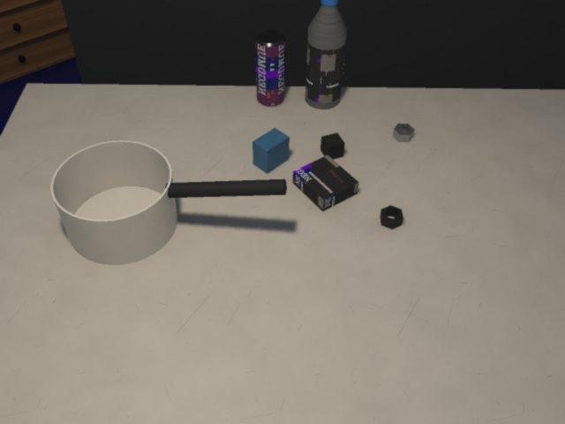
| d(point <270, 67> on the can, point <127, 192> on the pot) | 0.338 metres |
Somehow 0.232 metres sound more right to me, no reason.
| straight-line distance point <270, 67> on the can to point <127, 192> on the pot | 0.338 metres |
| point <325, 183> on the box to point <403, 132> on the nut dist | 0.205 metres |
